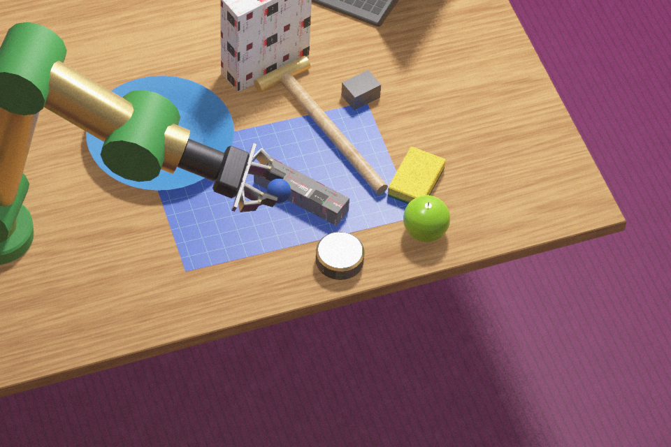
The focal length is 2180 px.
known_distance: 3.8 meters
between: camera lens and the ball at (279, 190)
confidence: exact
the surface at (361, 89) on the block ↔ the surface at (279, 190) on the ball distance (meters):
0.6
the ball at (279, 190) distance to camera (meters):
3.8
